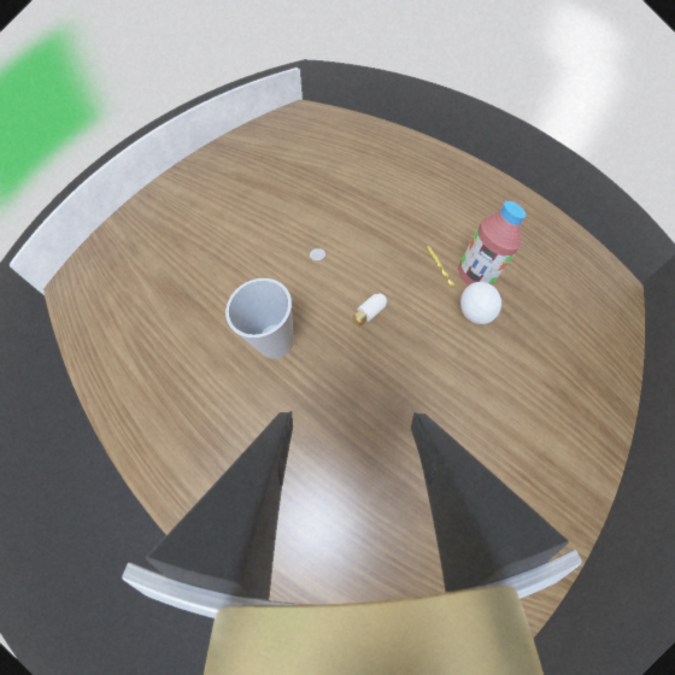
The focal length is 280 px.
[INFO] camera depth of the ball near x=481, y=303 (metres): 0.318
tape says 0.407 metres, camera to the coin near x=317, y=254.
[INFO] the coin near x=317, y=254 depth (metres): 0.407
